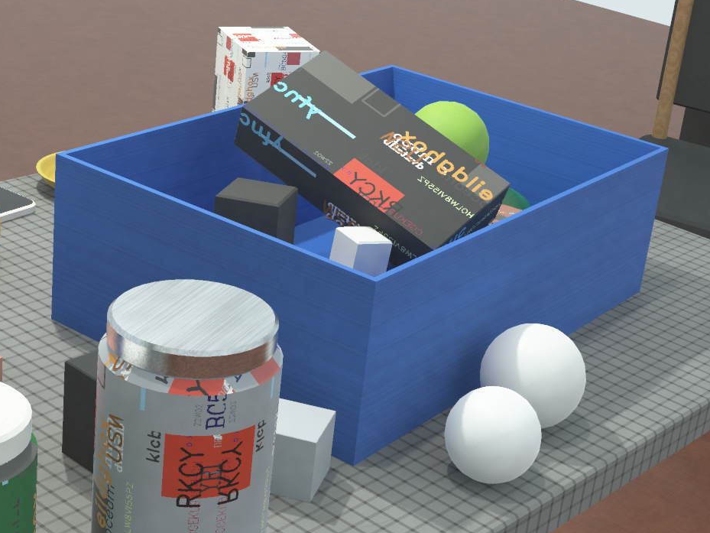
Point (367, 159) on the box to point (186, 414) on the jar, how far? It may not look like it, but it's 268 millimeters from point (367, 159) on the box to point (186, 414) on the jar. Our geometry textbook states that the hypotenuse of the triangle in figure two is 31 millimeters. 268 millimeters, as you mentioned.
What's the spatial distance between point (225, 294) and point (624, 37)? 3690 millimeters
